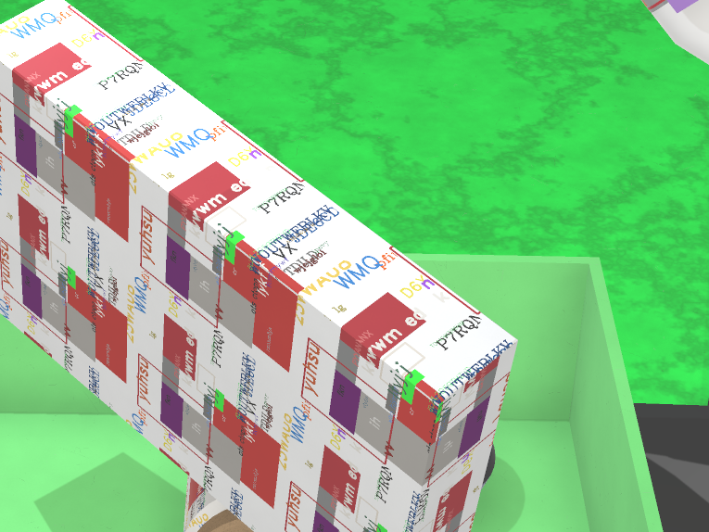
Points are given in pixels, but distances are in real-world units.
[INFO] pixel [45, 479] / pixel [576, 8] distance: 239.5 centimeters.
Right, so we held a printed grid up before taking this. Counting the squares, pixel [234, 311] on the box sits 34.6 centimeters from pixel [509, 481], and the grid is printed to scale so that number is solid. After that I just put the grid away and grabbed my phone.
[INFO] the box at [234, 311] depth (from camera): 93.7 centimeters.
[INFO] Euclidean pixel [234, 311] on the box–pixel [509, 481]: 34.6 centimeters.
